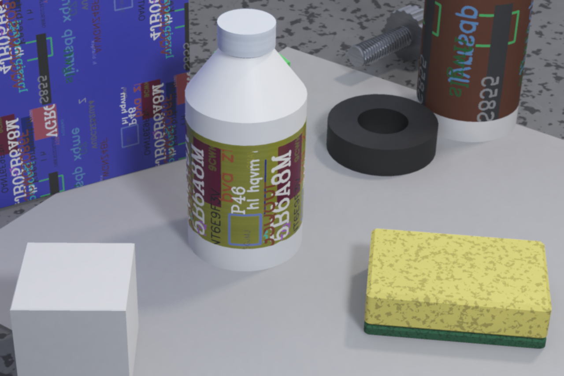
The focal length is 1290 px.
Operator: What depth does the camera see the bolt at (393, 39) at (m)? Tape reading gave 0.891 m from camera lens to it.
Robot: 0.891 m.
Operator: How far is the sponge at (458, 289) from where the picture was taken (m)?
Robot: 0.652 m.
